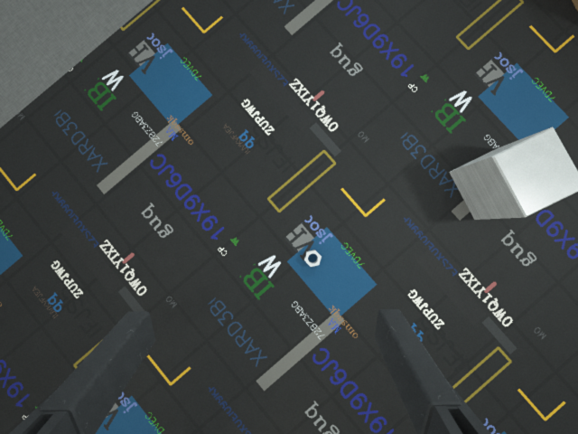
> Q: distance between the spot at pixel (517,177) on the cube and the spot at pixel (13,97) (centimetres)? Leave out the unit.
187.8
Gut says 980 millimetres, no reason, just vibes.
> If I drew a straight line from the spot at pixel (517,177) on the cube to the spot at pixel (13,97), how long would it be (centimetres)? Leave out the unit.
187.8
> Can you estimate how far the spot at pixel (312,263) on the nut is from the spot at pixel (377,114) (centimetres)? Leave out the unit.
14.6
